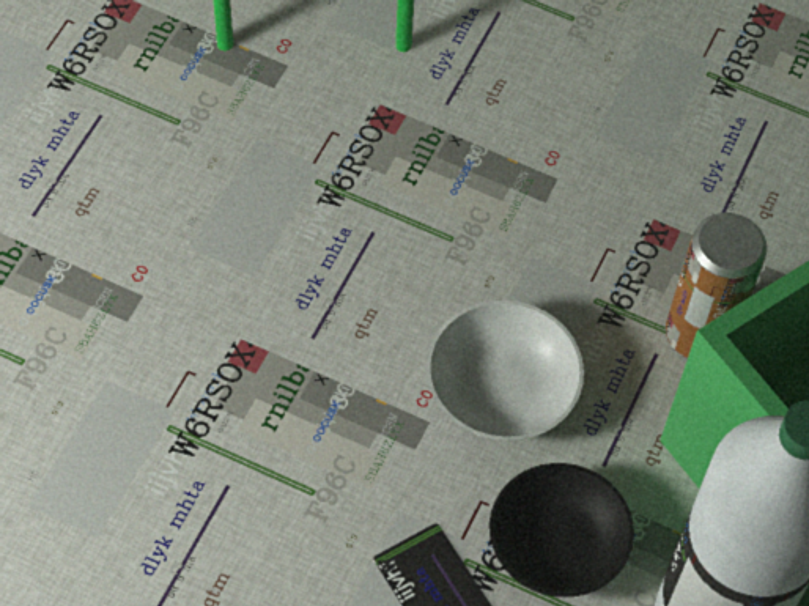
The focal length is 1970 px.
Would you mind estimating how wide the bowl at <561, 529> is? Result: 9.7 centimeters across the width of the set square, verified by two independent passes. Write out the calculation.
Distance from the camera ≈ 138.4 cm
Edge pixels: (490, 530), (633, 530)
Size in pixels = 633 - 490 = 143 px
Physical size = distance from the camera × size in pixels / focal length = 138.4 × 143 / 1970 = 10.0 cm
